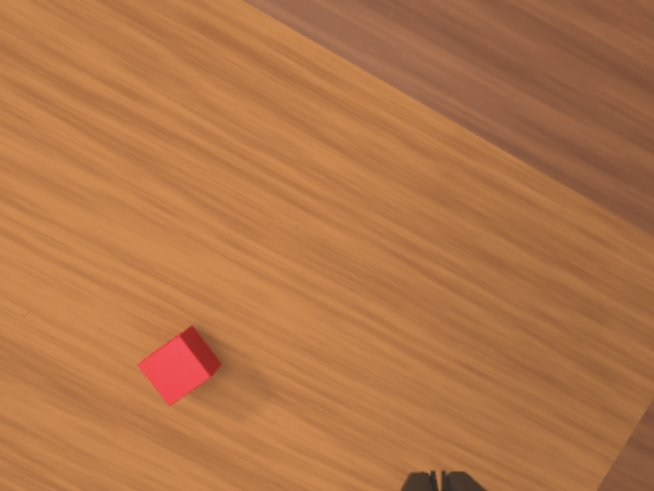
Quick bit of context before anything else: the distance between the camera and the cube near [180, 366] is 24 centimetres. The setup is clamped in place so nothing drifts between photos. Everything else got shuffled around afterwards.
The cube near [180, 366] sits 24 centimetres from the camera.
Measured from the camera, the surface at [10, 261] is 25.9 centimetres away.
